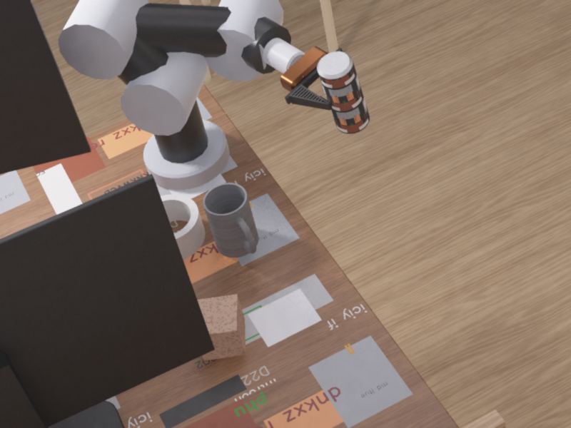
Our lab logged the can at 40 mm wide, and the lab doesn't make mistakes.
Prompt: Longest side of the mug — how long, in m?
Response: 0.09 m end to end.

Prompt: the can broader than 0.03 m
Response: Yes.

